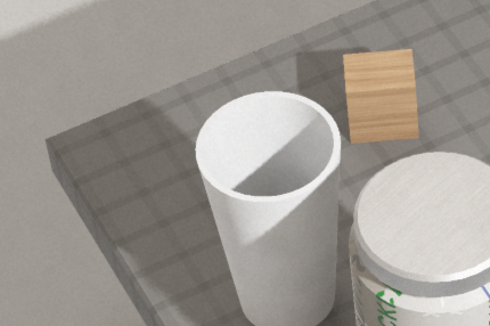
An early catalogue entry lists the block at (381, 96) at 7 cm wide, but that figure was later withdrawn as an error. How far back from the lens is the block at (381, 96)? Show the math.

True size ≈ 3.5 cm
Edges: (346, 99), (415, 93)
Size in pixels = √((415 - 346)² + (99 - 93)²) = 69 px
Focal length ≈ 2780 px
Depth = focal length × true size / size in pixels = 2780 × 3.5 / 69 = 141.0 cm
